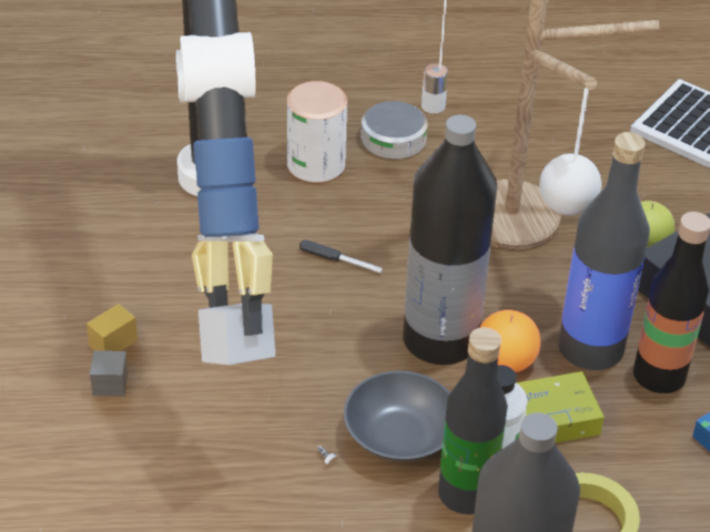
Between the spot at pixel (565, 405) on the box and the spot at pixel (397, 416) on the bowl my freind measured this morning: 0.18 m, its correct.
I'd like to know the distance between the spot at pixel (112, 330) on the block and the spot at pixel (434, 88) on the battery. 0.44 m
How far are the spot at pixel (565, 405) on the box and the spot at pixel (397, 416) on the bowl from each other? 0.18 m
